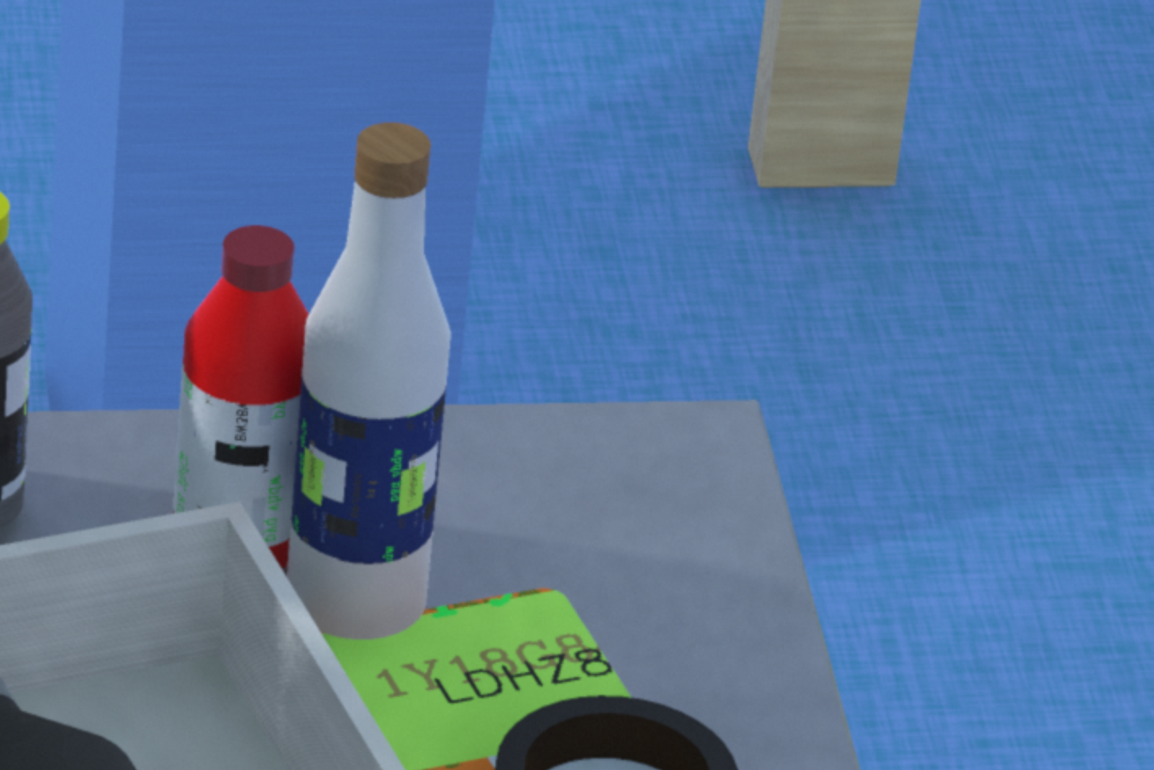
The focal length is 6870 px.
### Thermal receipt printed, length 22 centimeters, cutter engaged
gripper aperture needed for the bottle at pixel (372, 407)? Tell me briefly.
Around 6 centimeters, I'd say.

